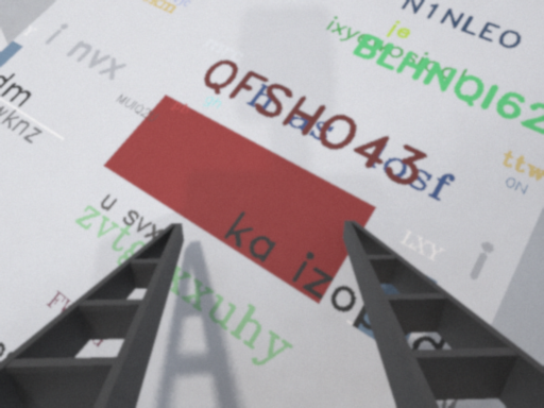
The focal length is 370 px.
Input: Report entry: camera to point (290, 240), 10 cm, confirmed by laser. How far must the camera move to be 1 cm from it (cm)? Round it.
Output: 9
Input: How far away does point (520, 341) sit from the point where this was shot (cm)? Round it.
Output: 9
